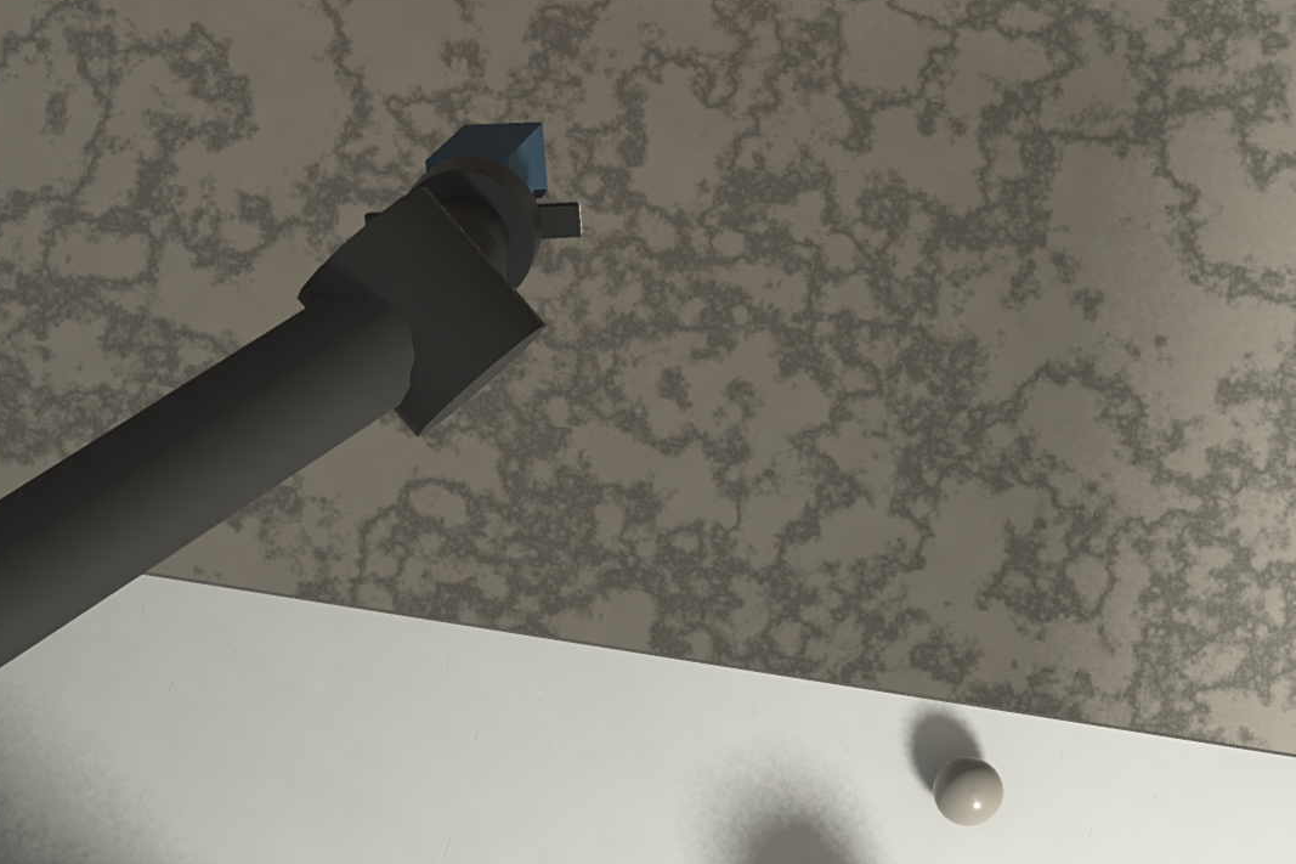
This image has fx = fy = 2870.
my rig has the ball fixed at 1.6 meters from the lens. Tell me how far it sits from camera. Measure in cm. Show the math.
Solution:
Depth: about 160.0 cm (your figure)
Answer: 160.0 cm
